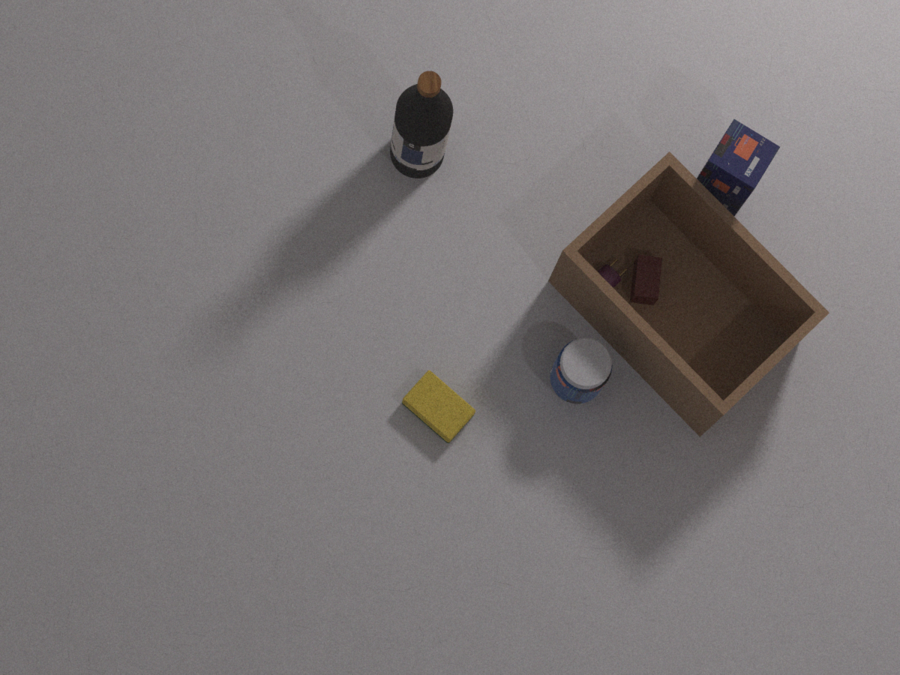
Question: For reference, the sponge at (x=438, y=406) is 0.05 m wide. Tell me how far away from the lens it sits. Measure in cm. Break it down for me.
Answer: Actual span ≈ 5.0 cm (from the question)
Edges: (424, 422), (452, 390)
Span in pixels = √((452 - 424)² + (422 - 390)²) = 43 px
Focal length ≈ 2150 px
Distance from the camera = focal length · actual span / span in pixels = 2150 · 5.0 / 43 = 250.0 cm
